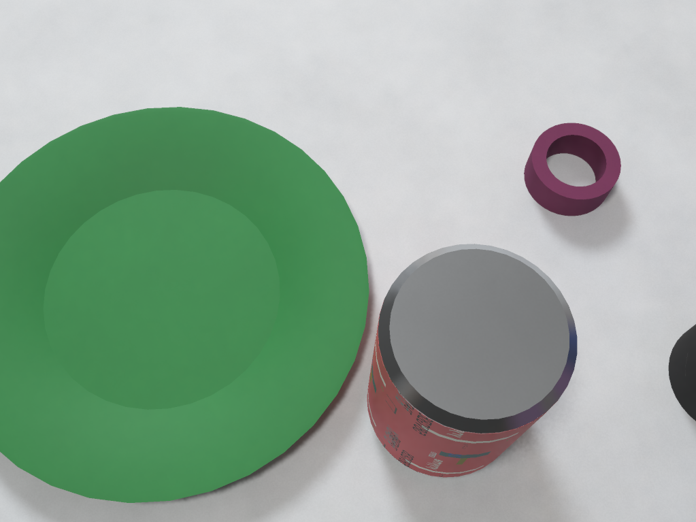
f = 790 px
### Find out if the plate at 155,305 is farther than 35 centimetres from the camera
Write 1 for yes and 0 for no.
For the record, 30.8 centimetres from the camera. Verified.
0

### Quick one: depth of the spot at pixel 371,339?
30.7 centimetres

